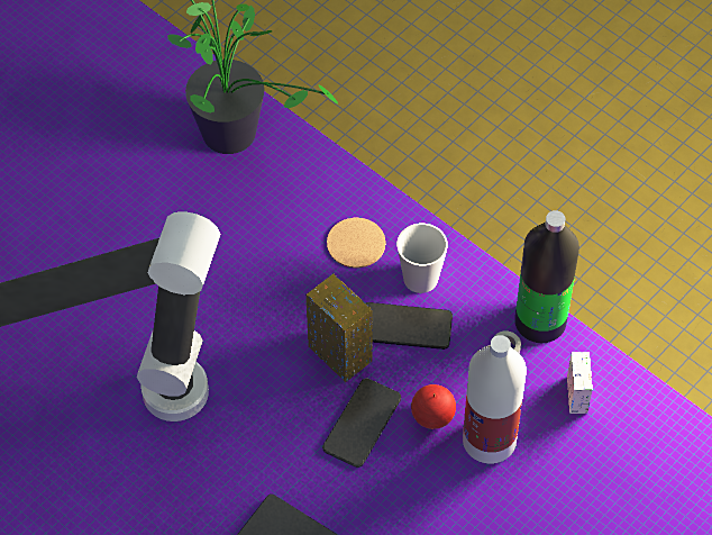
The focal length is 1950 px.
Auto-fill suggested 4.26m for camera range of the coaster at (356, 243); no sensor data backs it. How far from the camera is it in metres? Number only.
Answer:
3.38
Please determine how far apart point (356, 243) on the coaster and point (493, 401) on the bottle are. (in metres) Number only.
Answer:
0.51
